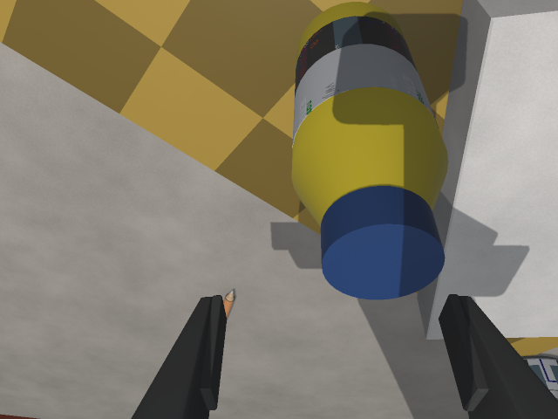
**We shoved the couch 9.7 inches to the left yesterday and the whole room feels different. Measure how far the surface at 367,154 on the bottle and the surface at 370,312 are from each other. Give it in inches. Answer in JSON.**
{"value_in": 9.6}

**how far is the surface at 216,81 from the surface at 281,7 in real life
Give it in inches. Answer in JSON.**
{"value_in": 1.8}

